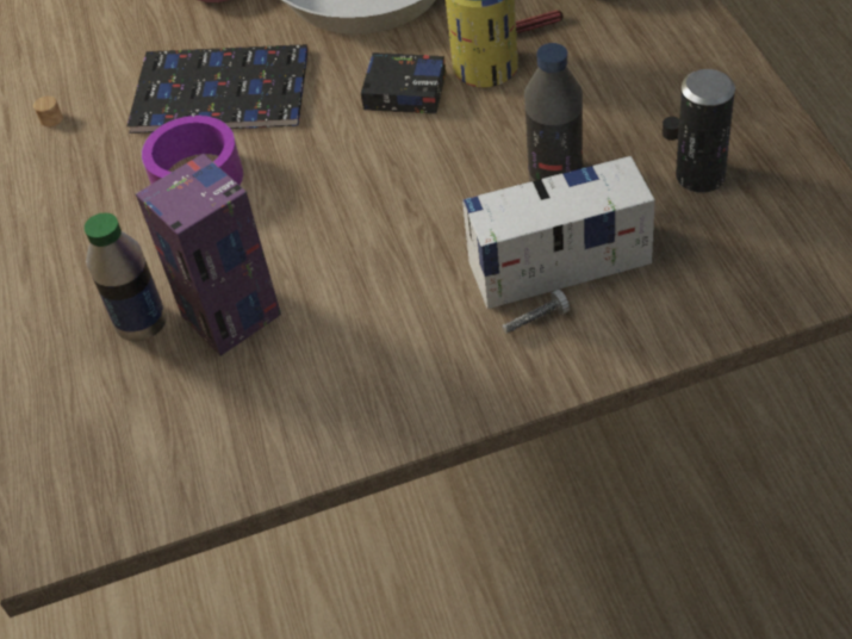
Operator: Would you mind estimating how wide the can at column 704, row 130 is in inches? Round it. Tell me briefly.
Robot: Width-wise, the can at column 704, row 130 comes in at 2 inches.
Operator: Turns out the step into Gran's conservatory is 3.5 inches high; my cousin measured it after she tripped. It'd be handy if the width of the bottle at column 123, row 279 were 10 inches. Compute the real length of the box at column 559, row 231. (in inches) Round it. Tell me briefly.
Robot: The longest visible dimension of the box at column 559, row 231 is 7 inches.
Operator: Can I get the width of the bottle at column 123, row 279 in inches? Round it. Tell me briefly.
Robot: The physical width of the bottle at column 123, row 279 comes out to 2 inches.
